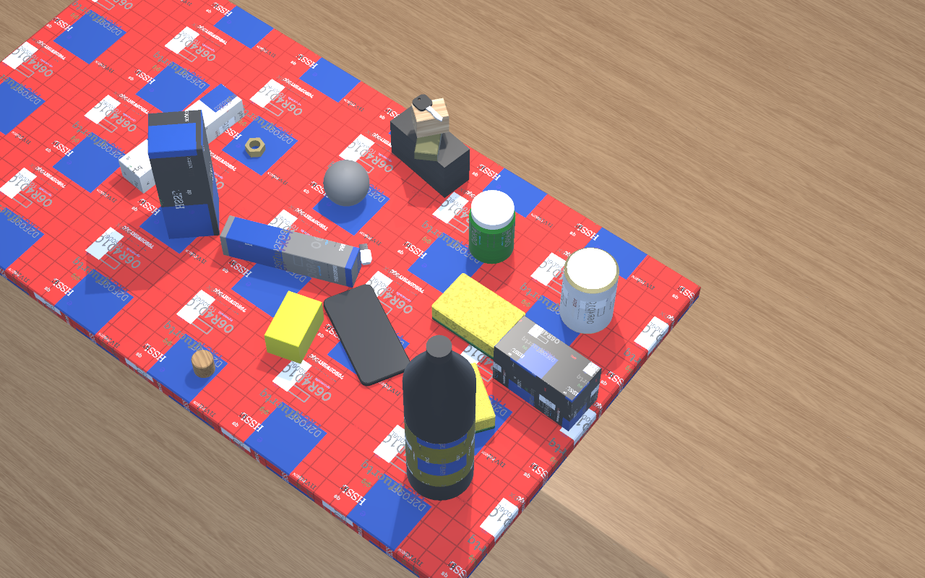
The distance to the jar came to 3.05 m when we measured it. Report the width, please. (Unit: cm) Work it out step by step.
Depth = 305.0 cm (as stated)
Endpoints: (469, 226), (515, 227)
Size in pixels = √((515 - 469)² + (227 - 226)²) = 46 px
Focal length ≈ 1640 px
True size = depth × size in pixels / focal length = 305.0 × 46 / 1640 = 8.6 cm
